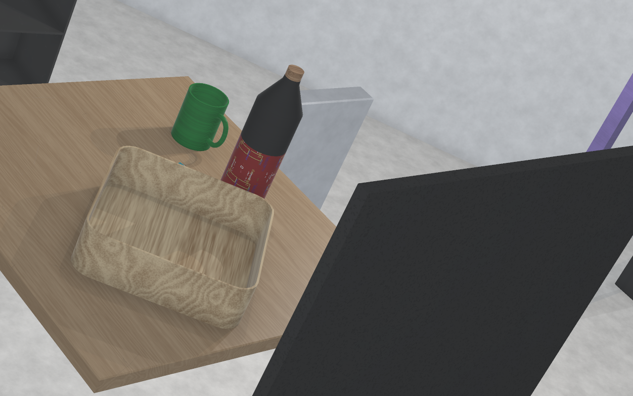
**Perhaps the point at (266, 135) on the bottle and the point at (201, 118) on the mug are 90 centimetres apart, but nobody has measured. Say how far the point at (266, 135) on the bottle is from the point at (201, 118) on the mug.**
25 centimetres

